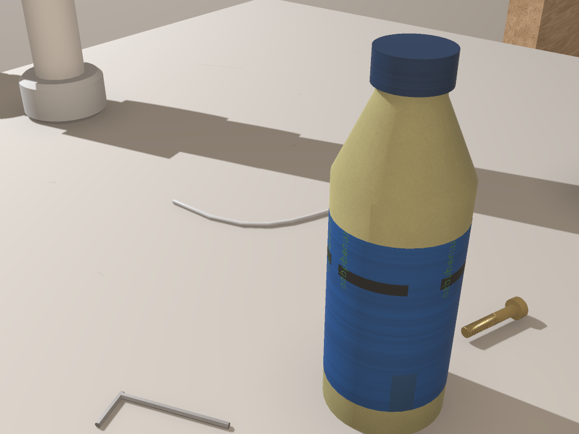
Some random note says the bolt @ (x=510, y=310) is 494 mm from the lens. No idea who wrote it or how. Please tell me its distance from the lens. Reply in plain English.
Its depth is about 357 mm.

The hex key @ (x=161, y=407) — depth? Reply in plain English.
307 mm from the camera.

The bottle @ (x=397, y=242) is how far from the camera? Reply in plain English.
Somewhere near 246 mm.

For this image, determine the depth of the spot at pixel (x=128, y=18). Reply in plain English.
About 3242 mm.

